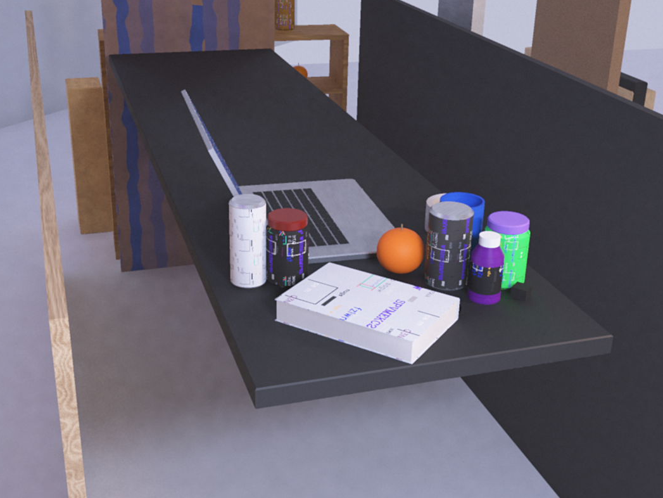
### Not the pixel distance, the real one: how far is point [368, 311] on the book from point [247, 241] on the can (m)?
approx. 0.22 m

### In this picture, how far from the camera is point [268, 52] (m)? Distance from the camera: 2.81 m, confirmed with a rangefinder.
2.81 m

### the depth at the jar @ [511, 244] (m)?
approx. 1.32 m

